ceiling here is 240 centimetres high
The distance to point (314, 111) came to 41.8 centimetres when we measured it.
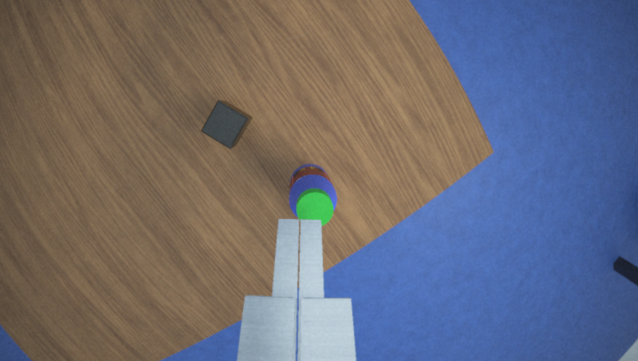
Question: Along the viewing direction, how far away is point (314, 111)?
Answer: 41.8 centimetres

